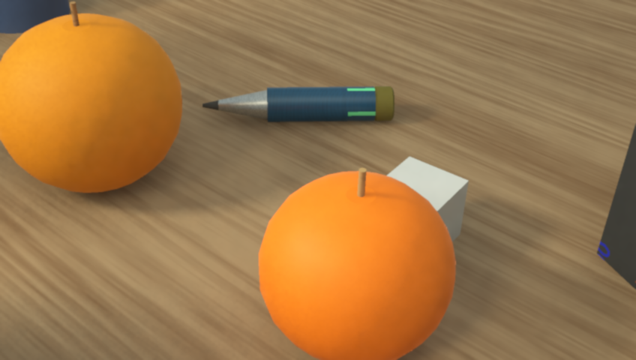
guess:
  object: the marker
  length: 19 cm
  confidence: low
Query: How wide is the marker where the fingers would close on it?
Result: Looks like 1.8 cm.
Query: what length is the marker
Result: 10 cm.
